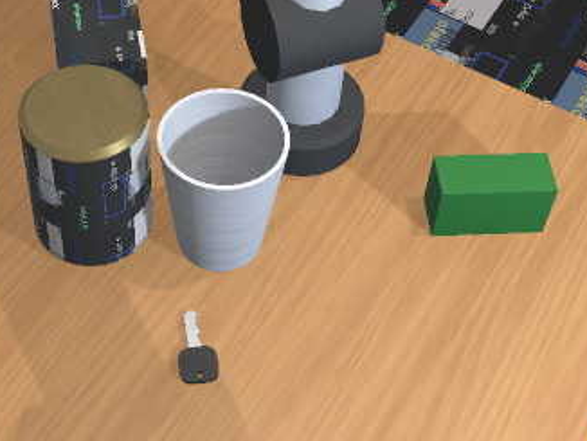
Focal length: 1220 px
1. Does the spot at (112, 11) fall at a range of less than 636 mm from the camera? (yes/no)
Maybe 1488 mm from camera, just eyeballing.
no
